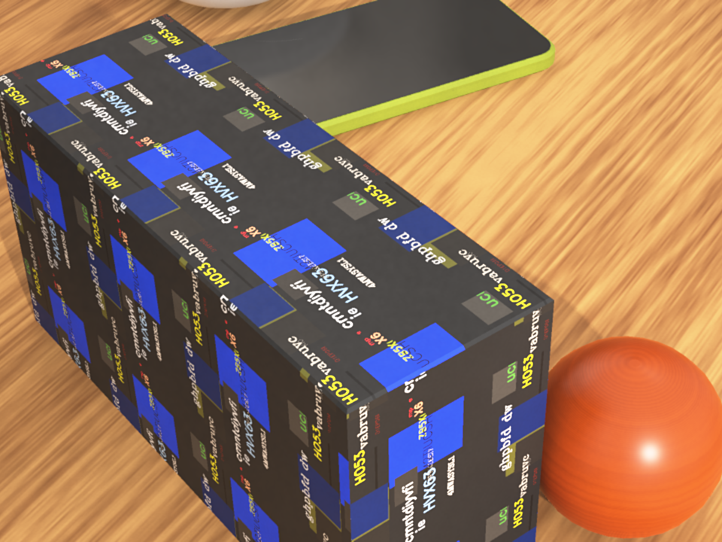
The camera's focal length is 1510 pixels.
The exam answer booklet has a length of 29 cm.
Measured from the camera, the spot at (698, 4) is 67 cm away.
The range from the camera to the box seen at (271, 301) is 37 cm.
